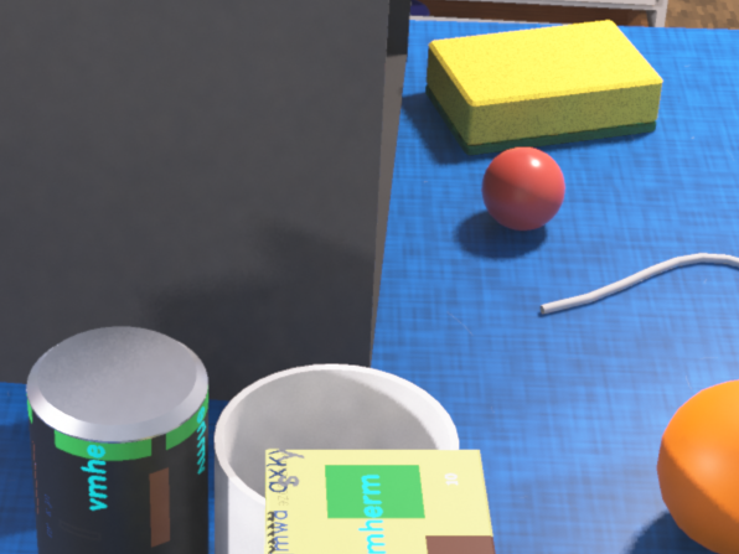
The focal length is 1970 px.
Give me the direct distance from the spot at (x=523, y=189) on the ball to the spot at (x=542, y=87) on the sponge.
4.1 inches

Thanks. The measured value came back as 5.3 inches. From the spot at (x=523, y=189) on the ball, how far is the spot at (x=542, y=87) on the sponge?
5.3 inches

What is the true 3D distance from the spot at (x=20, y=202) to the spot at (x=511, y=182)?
13.8 inches

